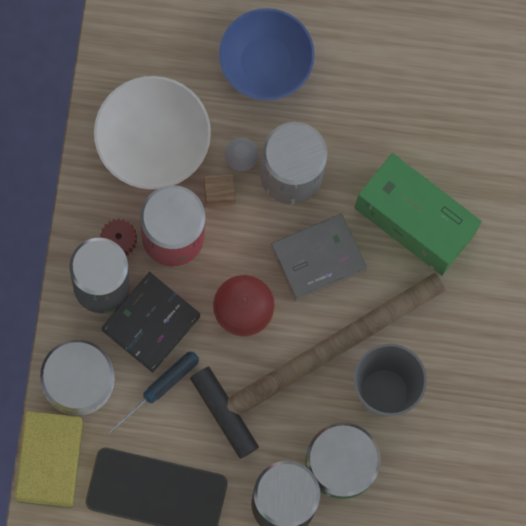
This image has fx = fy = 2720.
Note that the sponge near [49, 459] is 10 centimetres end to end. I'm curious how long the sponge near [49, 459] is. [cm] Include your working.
Physical span ≈ 10.0 cm, as given
No estimate is needed, so the answer is 10.0 cm.
